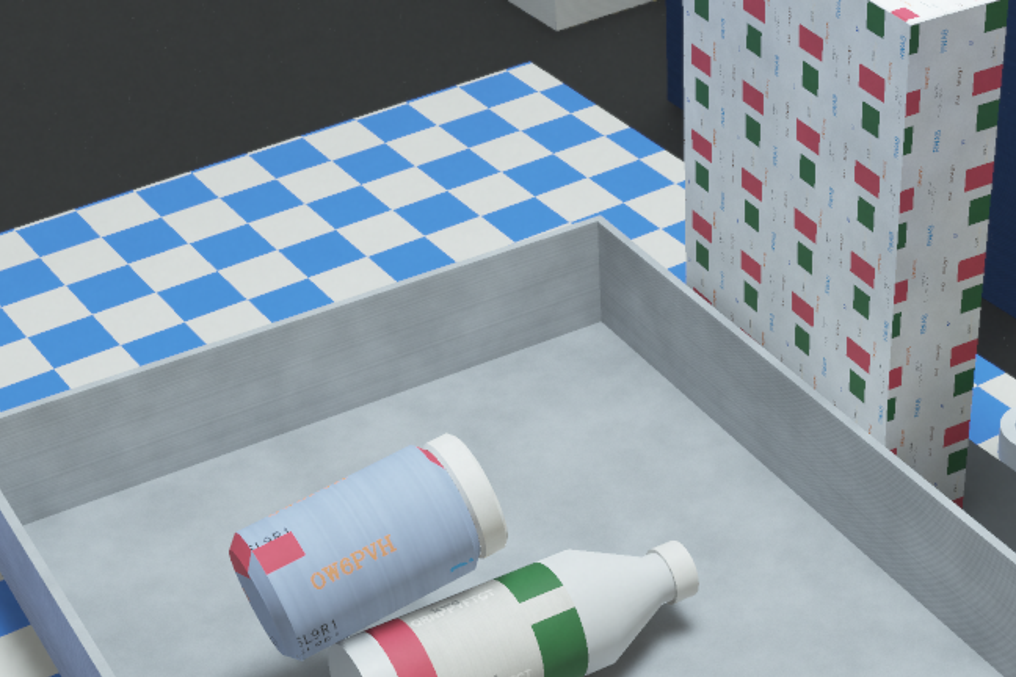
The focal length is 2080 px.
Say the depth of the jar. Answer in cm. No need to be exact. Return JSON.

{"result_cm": 96}

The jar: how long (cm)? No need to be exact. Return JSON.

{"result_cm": 12}

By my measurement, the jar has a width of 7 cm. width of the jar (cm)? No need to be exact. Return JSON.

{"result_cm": 7}

